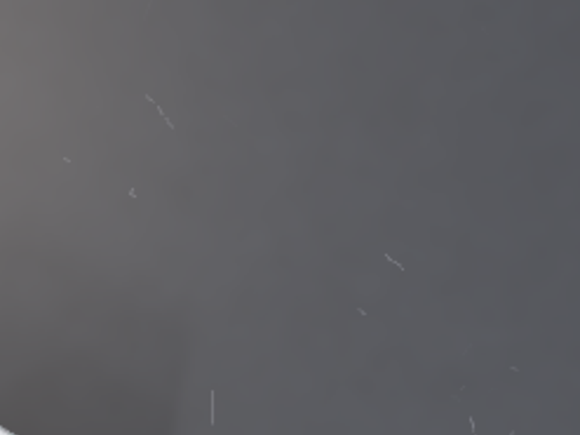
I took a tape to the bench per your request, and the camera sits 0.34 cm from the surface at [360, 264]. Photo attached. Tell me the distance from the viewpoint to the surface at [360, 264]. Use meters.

Roughly 0.34 m. The 0.34 cm figure must have the wrong number or unit.

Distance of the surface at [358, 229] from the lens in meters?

0.34 m

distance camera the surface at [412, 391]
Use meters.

0.32 m

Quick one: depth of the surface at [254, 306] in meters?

0.32 m

